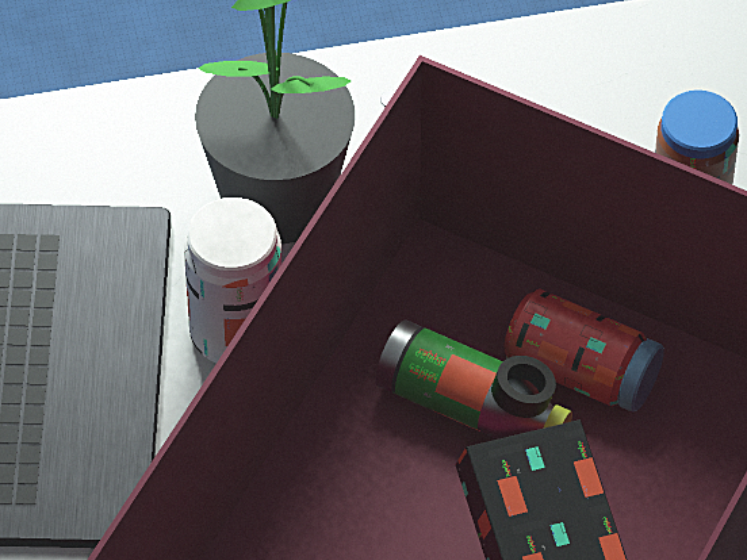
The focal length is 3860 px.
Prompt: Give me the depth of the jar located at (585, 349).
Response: 3.12 m

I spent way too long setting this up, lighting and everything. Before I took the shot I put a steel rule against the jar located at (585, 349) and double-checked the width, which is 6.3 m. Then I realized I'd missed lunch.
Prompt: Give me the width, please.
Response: That 6.3 m doesn't fit this picture. I'd estimate 0.06 m.

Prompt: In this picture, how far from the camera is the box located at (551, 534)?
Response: 2.96 m

